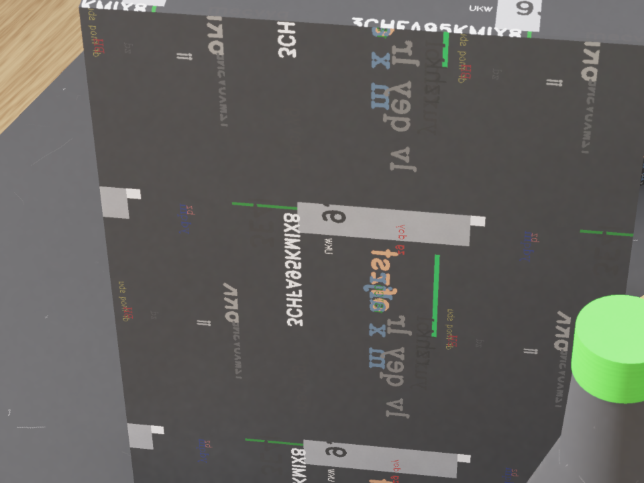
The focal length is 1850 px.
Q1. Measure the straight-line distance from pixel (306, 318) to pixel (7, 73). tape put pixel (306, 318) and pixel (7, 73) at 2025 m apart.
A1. I think there's been a mix-up: it looks like 2025 millimetres, not 2025 m.

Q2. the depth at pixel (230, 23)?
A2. 629 millimetres.

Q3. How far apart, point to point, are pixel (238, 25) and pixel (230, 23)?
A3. 3 millimetres.

